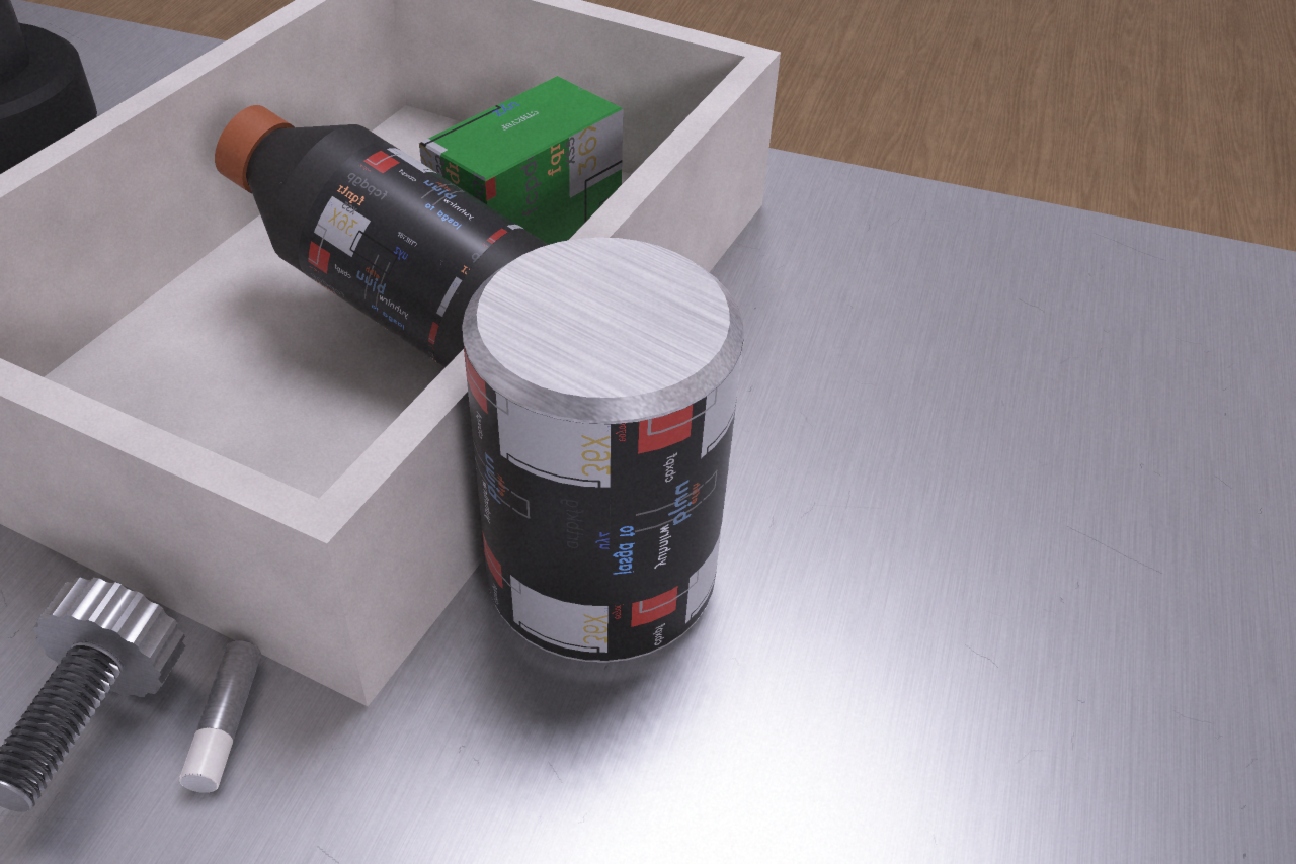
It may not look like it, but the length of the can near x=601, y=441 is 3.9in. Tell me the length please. You said it's 3.9in.
